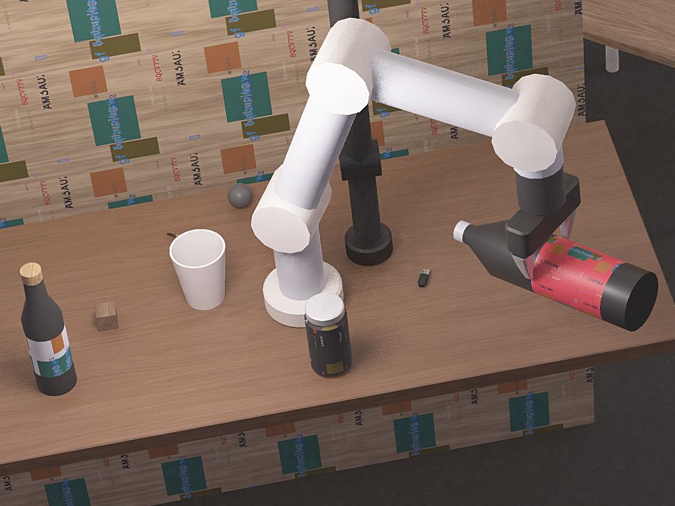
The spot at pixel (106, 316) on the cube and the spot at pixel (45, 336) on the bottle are 0.17 m apart.
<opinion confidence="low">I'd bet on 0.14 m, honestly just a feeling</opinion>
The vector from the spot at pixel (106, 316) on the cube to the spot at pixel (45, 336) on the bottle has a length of 0.17 m.
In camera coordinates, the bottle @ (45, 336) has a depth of 3.69 m.
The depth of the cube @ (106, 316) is 3.85 m.
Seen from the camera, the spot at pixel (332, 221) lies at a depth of 4 m.
